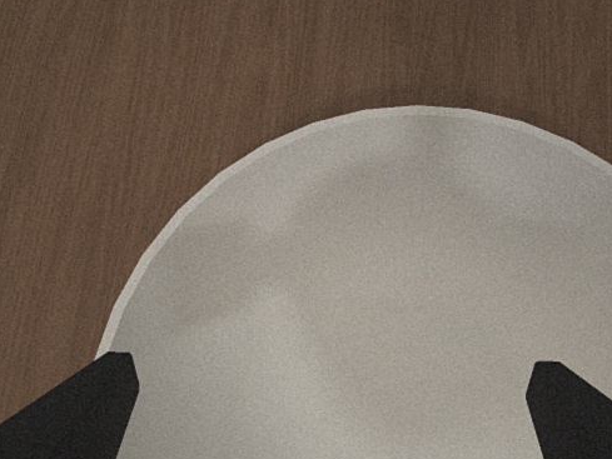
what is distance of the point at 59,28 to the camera 0.217 meters
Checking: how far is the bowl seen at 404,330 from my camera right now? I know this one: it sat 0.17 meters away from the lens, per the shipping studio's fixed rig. 0.17 meters
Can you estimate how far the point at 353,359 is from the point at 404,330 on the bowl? 0.02 meters
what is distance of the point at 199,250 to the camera 0.153 meters
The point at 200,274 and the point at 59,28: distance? 0.132 meters
